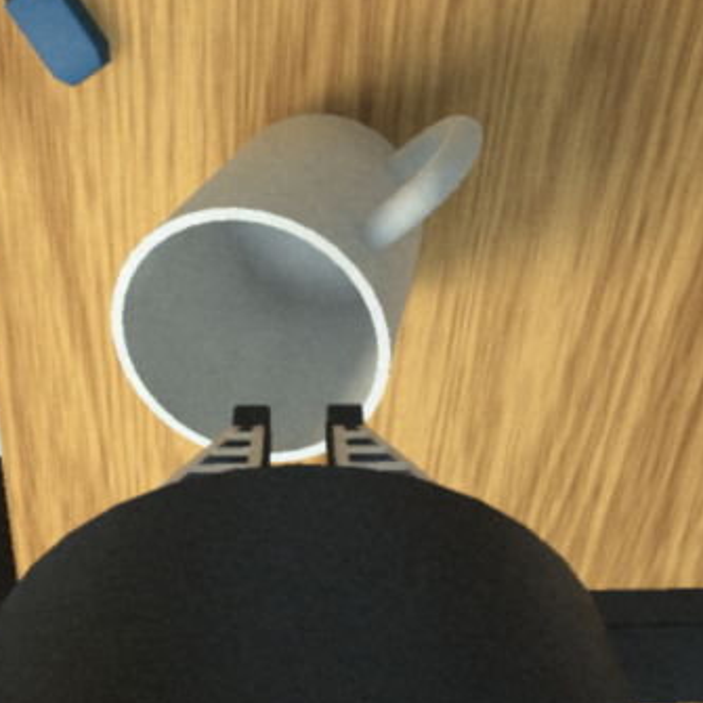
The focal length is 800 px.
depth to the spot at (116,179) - 31.1 cm
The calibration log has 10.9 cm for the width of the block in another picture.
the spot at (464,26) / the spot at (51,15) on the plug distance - 14.4 cm
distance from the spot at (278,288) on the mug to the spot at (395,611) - 26 cm
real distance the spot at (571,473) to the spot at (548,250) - 10.1 cm
